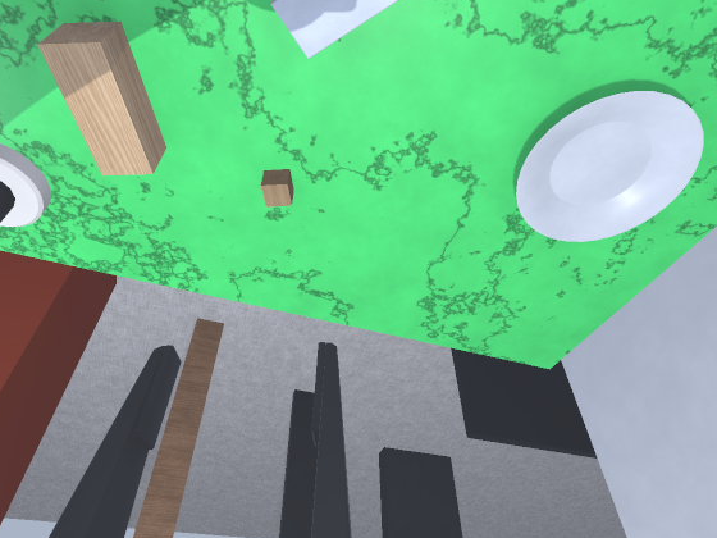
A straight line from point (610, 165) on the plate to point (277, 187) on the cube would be 13 inches long.
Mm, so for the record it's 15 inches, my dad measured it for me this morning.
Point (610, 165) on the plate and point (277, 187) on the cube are 15 inches apart.
